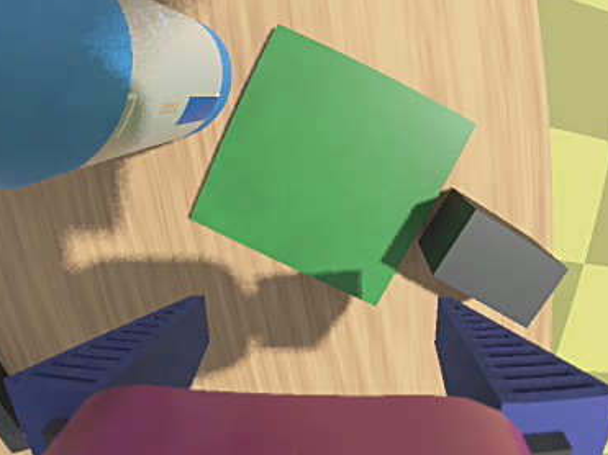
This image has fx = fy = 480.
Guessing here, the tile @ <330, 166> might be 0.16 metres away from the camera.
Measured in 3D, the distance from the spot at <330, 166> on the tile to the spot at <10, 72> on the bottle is 0.13 metres.
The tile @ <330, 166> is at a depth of 0.18 metres.
